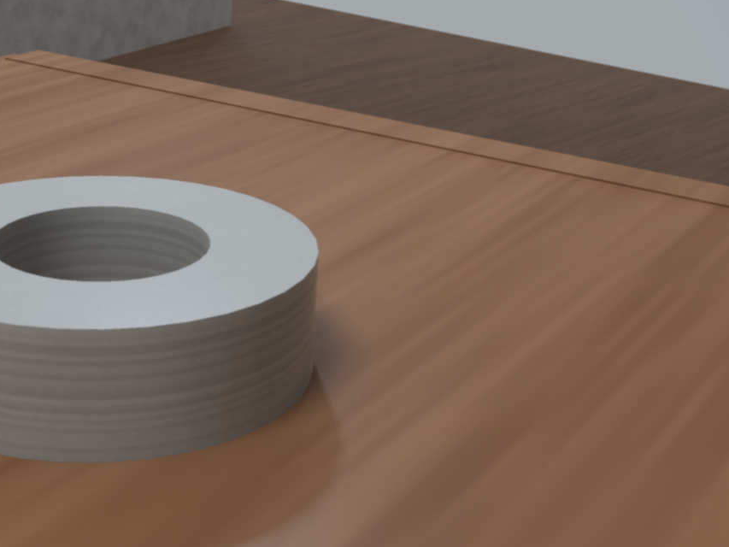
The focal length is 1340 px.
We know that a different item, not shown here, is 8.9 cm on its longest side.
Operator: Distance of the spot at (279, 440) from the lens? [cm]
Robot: 18.2 cm
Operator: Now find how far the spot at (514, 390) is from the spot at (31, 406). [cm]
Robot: 7.2 cm
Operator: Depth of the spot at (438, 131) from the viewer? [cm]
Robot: 33.5 cm
